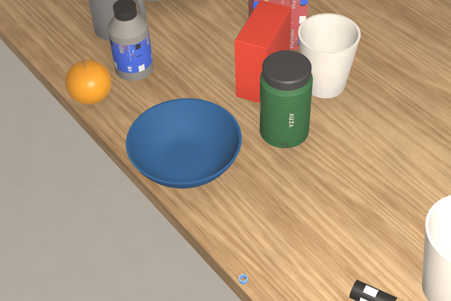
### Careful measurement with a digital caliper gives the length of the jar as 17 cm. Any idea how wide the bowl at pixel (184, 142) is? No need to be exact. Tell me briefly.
19 cm wide.

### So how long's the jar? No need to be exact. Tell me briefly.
It's 17 cm long.

